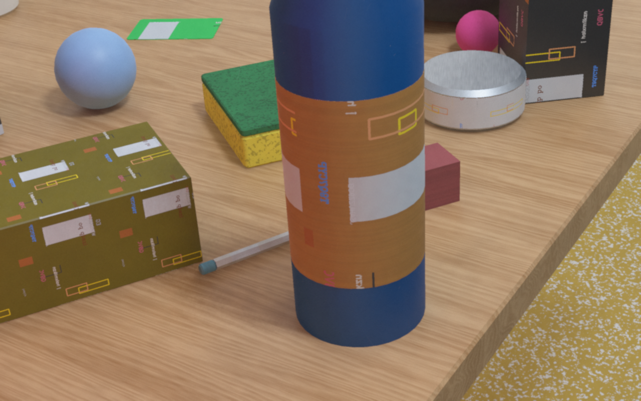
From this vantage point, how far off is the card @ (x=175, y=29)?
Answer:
99.3 cm
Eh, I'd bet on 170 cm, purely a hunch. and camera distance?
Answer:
99.3 cm
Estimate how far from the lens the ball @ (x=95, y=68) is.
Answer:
80.3 cm
